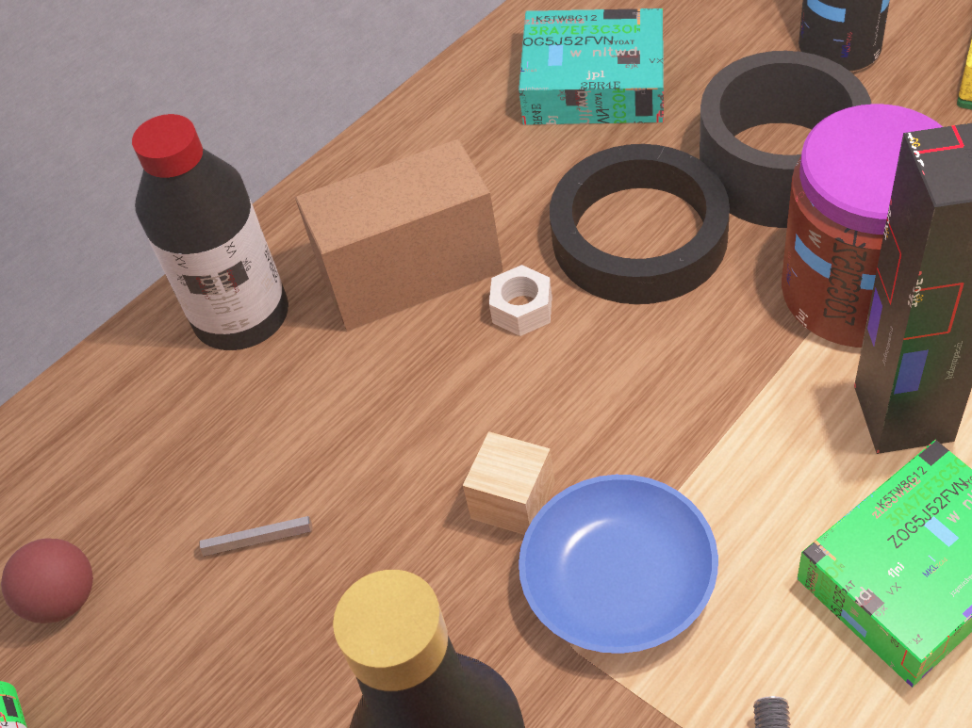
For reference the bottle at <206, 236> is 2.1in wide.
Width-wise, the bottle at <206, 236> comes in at 2.1in.
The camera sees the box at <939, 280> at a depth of 21.9in.
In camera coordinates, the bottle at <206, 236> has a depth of 25.6in.
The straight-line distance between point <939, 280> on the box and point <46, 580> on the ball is 16.7in.
